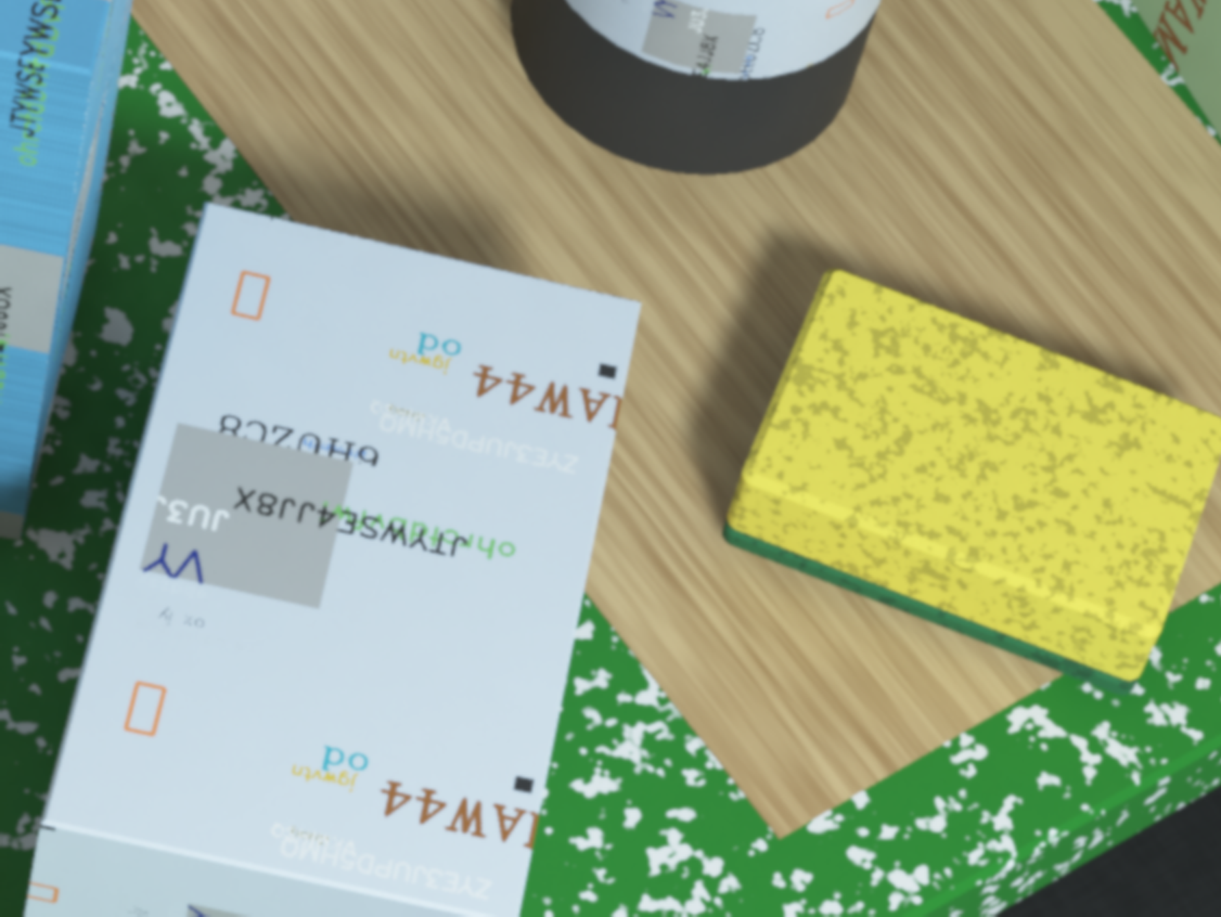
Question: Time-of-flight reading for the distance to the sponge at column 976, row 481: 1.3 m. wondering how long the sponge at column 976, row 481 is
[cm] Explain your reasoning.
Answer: Distance ≈ 130.0 cm, as given
Endpoints: (773, 402), (1183, 560)
Span in pixels = √((1183 − 773)² + (560 − 402)²) = 439 px
Focal length ≈ 5540 px
True span = distance × span in pixels / focal length = 130.0 × 439 / 5540 = 10.3 cm
